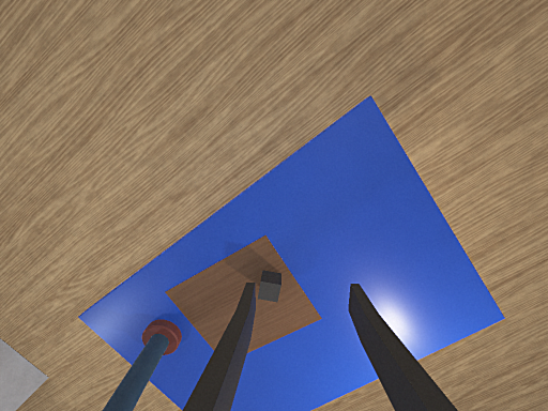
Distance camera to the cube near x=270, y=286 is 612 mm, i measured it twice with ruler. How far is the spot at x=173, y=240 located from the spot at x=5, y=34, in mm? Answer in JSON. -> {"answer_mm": 1610}
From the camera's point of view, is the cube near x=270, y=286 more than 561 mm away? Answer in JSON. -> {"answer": true}
